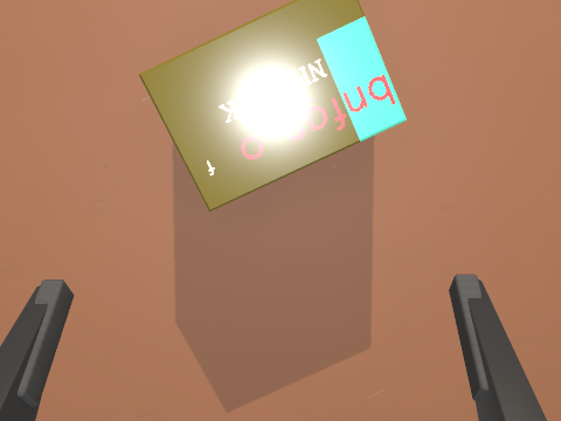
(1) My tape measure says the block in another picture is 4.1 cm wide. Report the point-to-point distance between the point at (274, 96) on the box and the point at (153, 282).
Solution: 12.4 cm.
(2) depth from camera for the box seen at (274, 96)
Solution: 17.9 cm.
